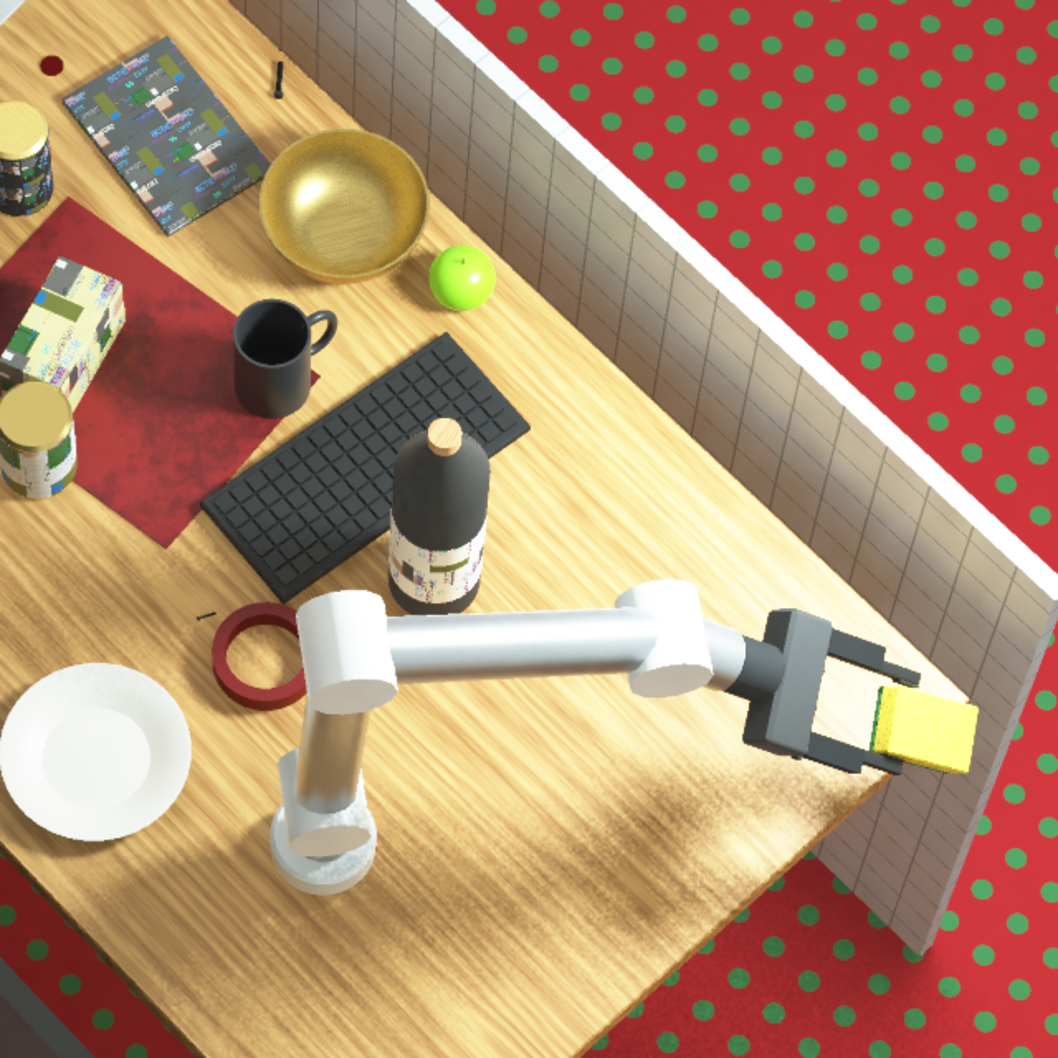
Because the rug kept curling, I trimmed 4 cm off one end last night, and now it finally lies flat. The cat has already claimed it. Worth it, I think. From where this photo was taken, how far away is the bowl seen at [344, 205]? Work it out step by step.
Physical span ~ 16.5 cm
Opposite edges: (260, 206), (428, 206)
Span in pixels = 428 - 260 = 168 px
Focal length ~ 4490 px
Depth = focal length * physical span / span in pixels = 4490 * 16.5 / 168 = 441.0 cm
